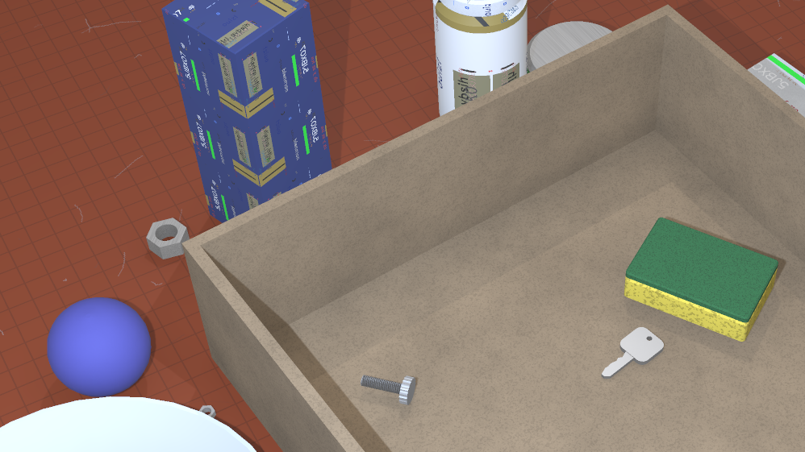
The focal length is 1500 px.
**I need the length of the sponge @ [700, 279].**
98 mm.

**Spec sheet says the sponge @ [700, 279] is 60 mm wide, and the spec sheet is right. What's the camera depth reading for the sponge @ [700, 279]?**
980 mm.

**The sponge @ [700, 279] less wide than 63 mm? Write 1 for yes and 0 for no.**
1

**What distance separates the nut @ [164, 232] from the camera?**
1027 mm.

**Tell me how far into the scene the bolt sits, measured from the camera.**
938 mm.

